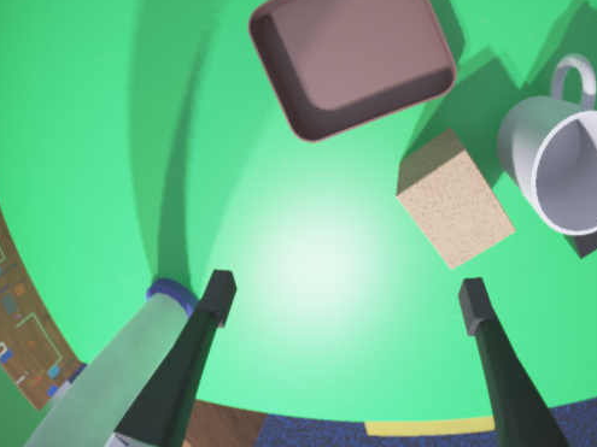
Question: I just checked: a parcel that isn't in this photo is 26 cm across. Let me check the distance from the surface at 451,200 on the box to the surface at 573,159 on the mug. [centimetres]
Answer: 14.8 cm.

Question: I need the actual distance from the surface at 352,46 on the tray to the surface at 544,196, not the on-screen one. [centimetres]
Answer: 20.4 cm.

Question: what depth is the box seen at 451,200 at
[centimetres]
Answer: 20.3 cm.

